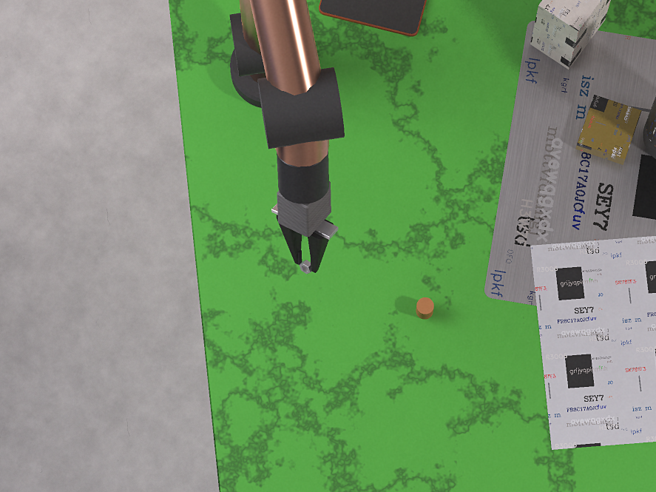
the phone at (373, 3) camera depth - 358 cm
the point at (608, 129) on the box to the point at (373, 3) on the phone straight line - 39 cm
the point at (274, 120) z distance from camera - 298 cm
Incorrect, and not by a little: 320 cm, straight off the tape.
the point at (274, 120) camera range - 320 cm
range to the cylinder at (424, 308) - 368 cm
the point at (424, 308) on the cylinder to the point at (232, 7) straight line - 58 cm
